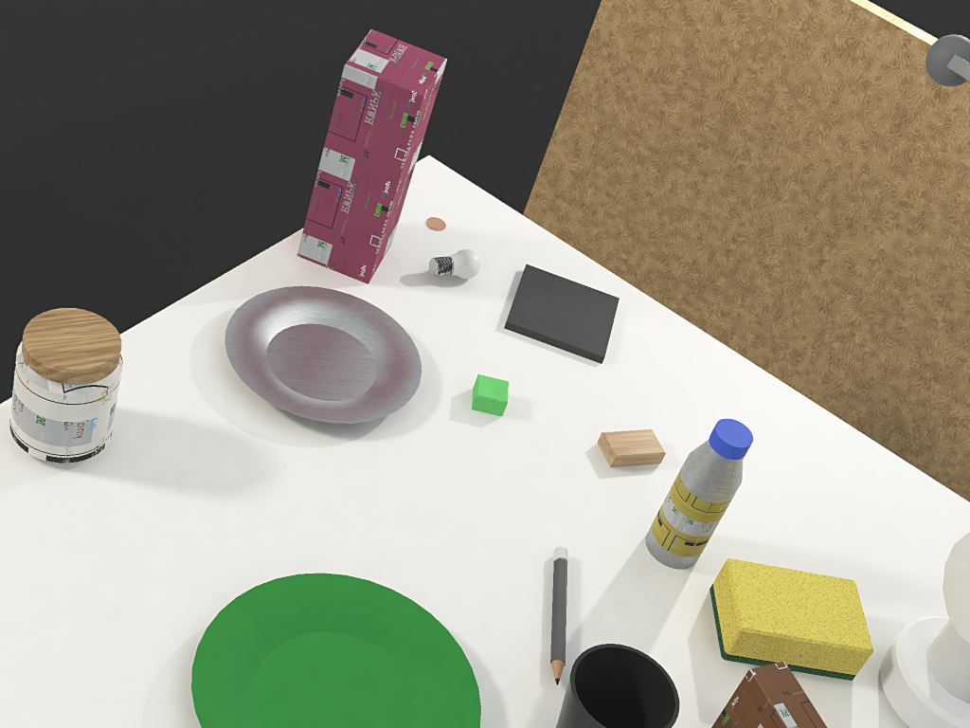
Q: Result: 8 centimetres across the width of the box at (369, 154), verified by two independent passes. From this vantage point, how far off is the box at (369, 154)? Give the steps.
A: Actual size ≈ 8.0 cm (from the question)
Edge pixels: (325, 143), (413, 169)
Size in pixels = sqrt((413 - 325)^2 + (169 - 143)^2) = 92 px
Focal length ≈ 1500 px
Distance from the camera = focal length * actual size / size in pixels = 1500 * 8.0 / 92 = 130.4 cm
